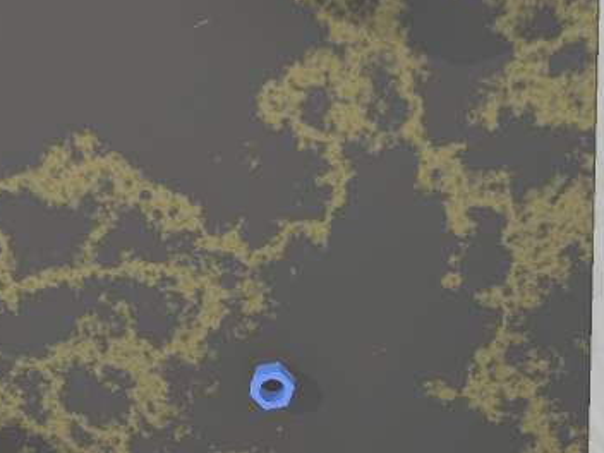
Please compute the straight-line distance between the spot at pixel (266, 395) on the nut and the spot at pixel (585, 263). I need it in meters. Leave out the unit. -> 0.14
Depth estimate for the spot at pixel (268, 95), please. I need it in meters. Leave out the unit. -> 0.2
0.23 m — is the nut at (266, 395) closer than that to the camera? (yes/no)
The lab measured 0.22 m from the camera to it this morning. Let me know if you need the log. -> yes
